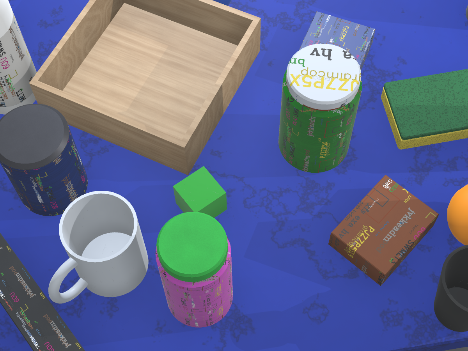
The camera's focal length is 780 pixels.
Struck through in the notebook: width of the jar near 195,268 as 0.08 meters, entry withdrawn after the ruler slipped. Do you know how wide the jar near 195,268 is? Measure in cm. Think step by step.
Depth ≈ 67.9 cm
Endpoints: (159, 271), (231, 268)
Size in the image = sqrt((231 - 159)^2 + (271 - 268)^2) = 72 px
True size = depth * size in the image / focal length = 67.9 * 72 / 780 = 6.3 cm
